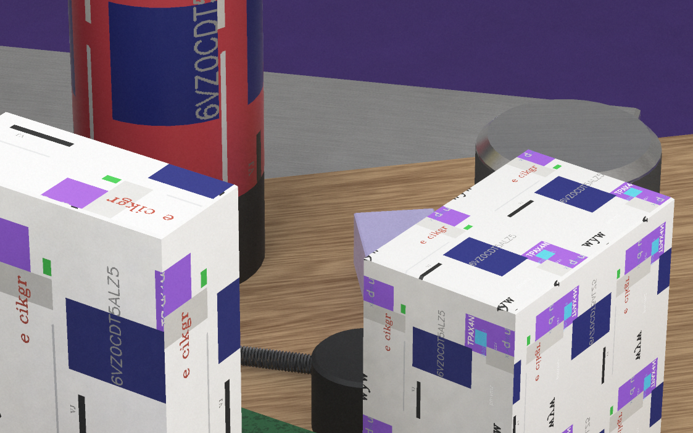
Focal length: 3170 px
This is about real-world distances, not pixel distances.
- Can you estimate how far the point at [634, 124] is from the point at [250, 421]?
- Approximately 17.3 cm
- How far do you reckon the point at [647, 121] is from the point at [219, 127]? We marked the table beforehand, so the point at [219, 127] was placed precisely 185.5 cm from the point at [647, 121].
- 185.5 cm
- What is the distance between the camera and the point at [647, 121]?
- Approximately 305.6 cm
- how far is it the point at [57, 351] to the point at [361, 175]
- Approximately 40.8 cm
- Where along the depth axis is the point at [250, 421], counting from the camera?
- Approximately 112.9 cm
